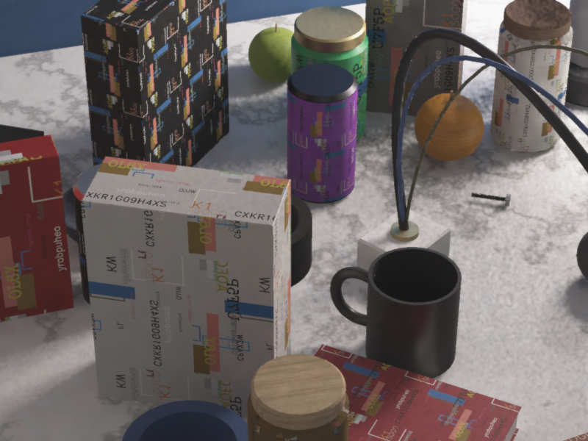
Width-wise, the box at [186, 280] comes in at 0.16 metres.
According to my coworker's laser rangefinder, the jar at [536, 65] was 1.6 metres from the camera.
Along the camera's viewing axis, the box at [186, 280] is 1.28 metres out.
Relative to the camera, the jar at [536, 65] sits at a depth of 1.6 metres.
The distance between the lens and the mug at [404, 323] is 1.36 metres.
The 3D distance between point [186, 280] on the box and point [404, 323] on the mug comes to 0.19 metres.
